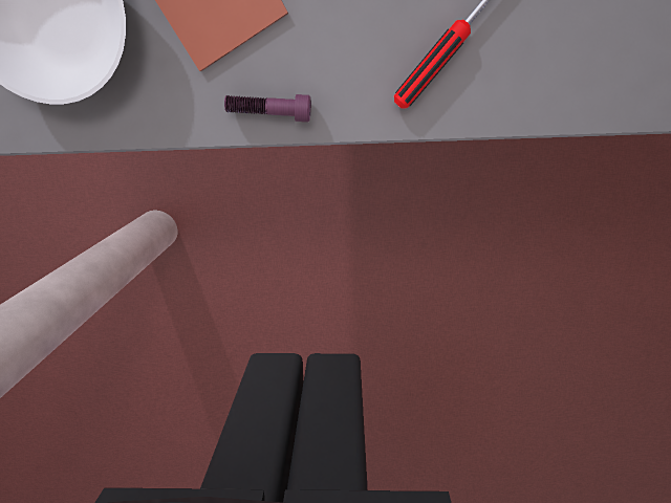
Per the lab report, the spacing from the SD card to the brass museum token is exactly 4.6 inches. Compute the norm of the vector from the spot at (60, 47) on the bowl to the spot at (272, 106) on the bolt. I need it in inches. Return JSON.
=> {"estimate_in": 6.1}
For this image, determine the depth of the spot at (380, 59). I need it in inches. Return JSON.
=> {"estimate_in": 12.2}
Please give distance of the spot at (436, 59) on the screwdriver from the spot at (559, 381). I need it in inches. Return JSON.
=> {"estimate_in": 42.4}
